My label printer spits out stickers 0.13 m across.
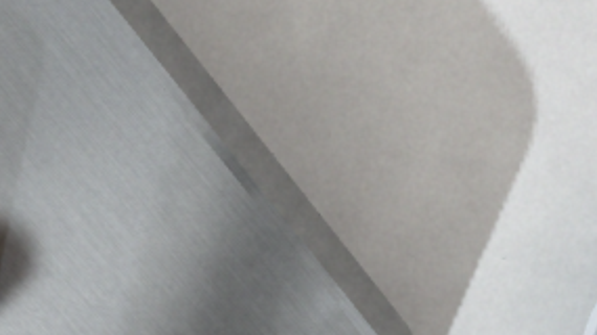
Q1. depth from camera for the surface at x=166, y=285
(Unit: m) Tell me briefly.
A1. About 0.27 m.

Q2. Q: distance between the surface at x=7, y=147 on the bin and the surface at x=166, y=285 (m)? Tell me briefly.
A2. Close to 0.07 m.

